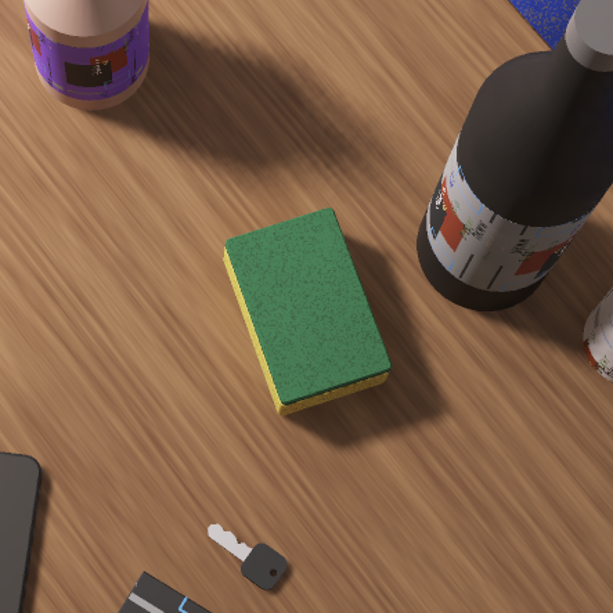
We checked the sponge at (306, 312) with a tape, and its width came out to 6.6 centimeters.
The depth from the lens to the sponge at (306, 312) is 96.4 centimeters.
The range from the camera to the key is 95.5 centimeters.
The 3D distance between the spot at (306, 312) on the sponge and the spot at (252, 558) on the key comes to 13.6 centimeters.
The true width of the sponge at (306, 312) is 6.6 centimeters.
